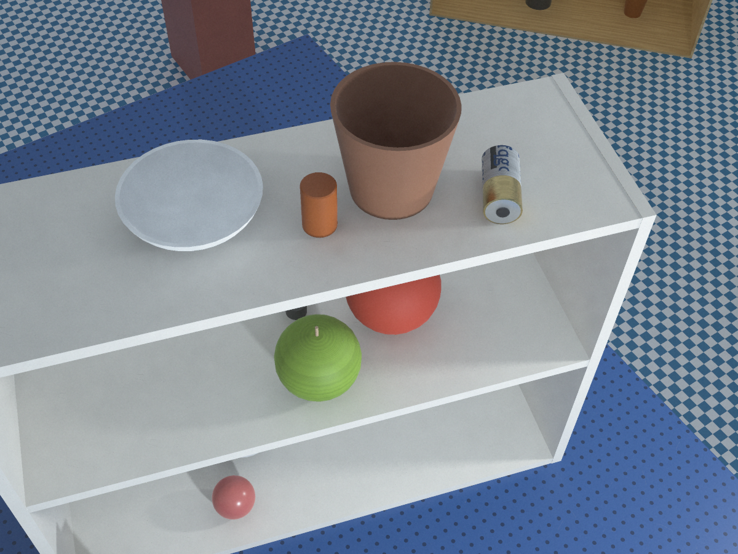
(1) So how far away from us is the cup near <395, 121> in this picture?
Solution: Its depth is about 645 mm.
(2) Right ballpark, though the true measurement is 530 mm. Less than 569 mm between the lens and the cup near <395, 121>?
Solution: Yep
